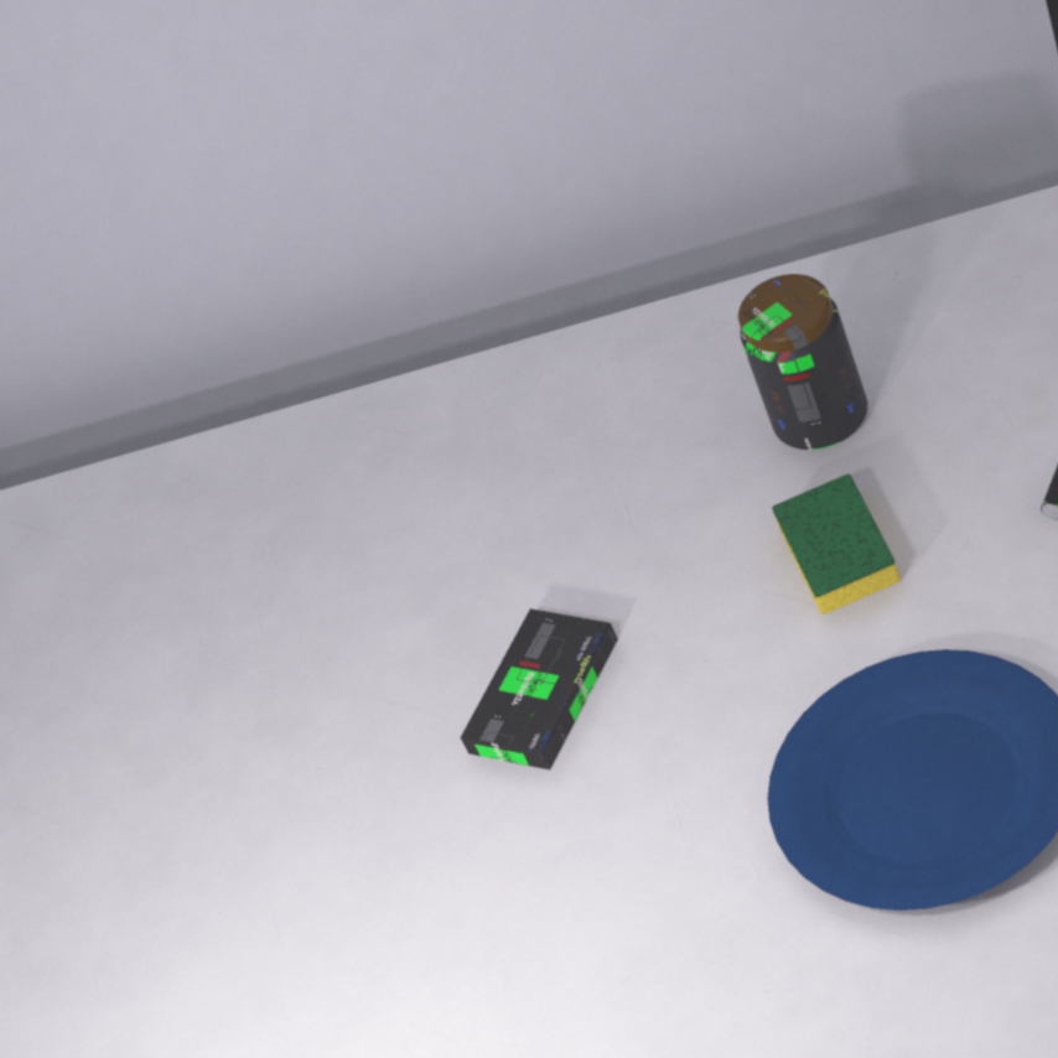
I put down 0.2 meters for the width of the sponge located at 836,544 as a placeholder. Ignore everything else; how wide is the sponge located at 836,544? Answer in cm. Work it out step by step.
Depth ≈ 239.7 cm
Opposite edges: (795, 562), (876, 524)
Size in pixels = sqrt((876 - 795)^2 + (562 - 524)^2) = 89 px
Focal length ≈ 3270 px
Physical size = depth * size in pixels / focal length = 239.7 * 89 / 3270 = 6.5 cm
